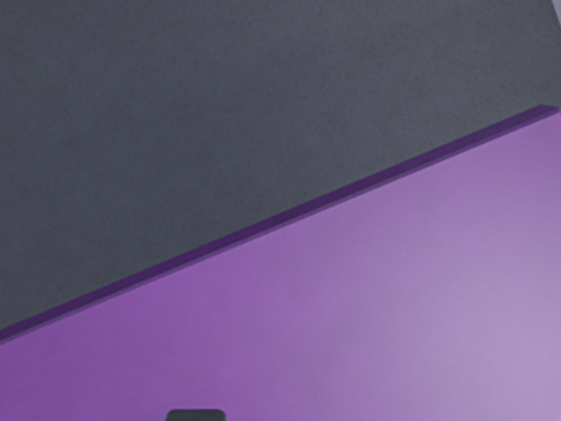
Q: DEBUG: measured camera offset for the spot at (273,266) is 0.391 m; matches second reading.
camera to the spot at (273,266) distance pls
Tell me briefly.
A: Seen from the camera, the spot at (273,266) lies at a depth of 0.391 m.
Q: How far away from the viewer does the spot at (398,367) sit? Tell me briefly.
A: In camera coordinates, the spot at (398,367) has a depth of 0.408 m.
